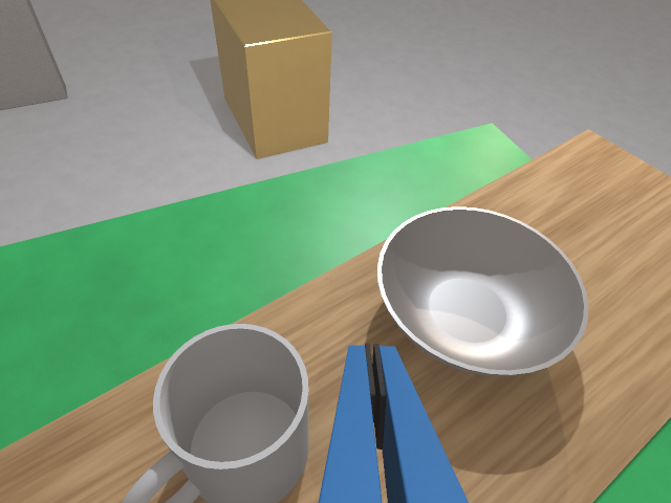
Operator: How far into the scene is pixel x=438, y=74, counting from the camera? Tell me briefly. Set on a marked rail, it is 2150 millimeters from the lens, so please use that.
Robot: 2150 millimeters from the camera.
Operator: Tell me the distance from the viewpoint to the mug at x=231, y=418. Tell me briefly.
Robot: Depth: 290 millimeters.
